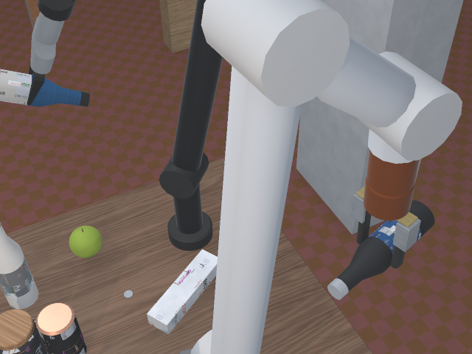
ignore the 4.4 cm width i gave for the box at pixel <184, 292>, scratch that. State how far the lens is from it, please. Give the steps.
Physical span ~ 5.5 cm
Edges: (174, 282), (195, 300)
Span in the image = sqrt((195 - 174)**2 + (300 - 282)**2) = 28 px
Focal length ~ 610 px
Distance = focal length * physical span / span in the image = 610 * 5.5 / 28 = 119.8 cm
